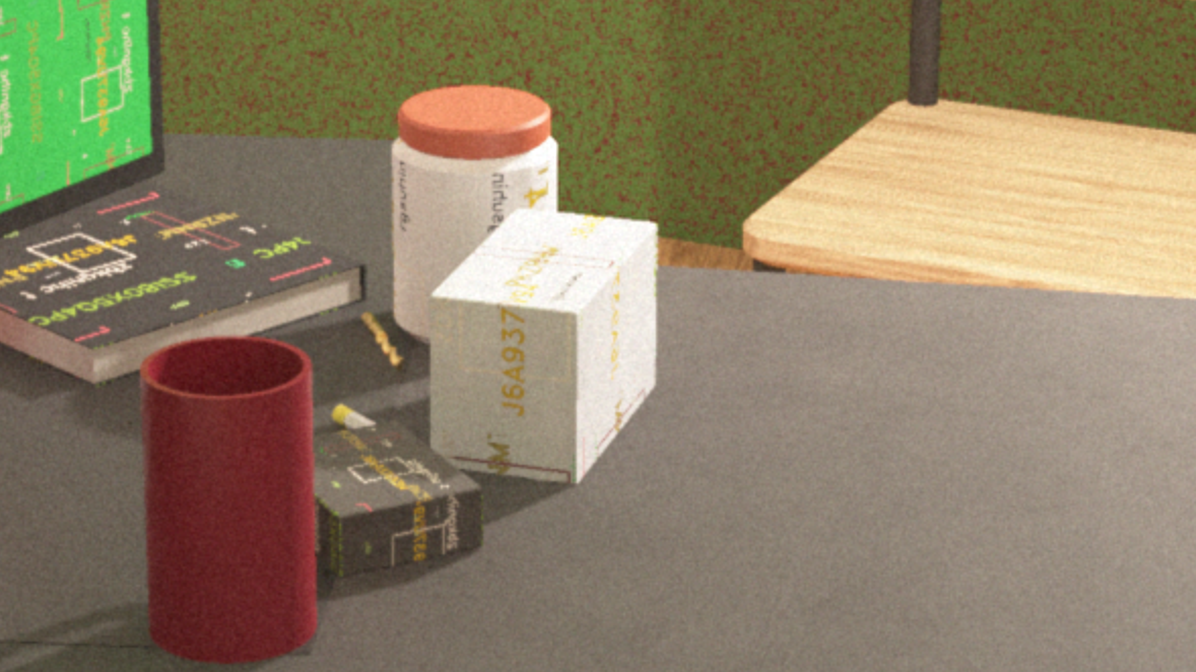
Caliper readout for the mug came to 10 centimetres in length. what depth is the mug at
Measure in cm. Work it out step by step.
Actual size = 10.0 cm (from the question)
Endpoints: (225, 335), (231, 662)
Size in pixels = sqrt((231 - 225)^2 + (662 - 335)^2) = 327 px
Focal length ≈ 3790 px
Distance = focal length * actual size / size in pixels = 3790 * 10.0 / 327 = 115.9 cm
